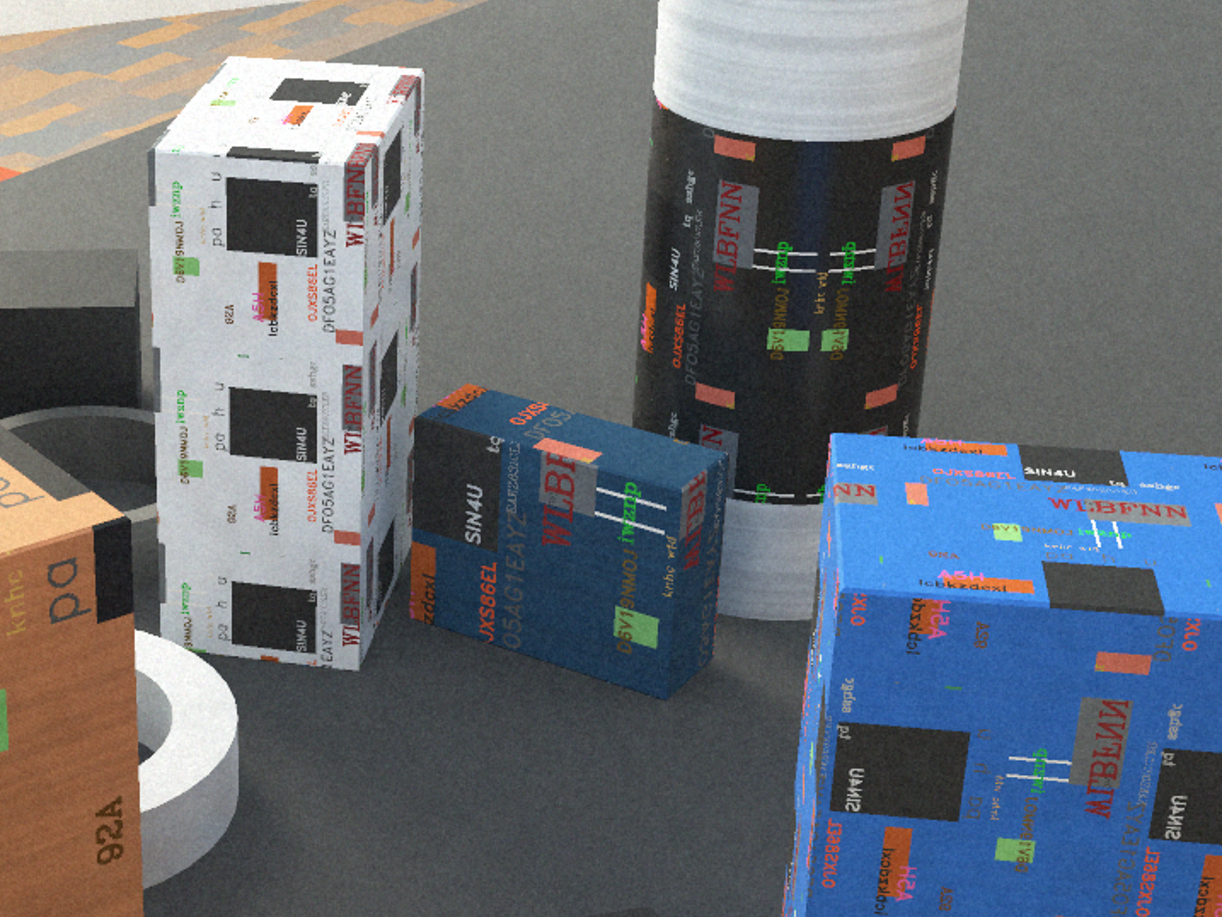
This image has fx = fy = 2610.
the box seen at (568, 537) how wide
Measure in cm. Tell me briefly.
roughly 9.4 cm
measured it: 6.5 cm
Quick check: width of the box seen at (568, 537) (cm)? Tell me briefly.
6.5 cm
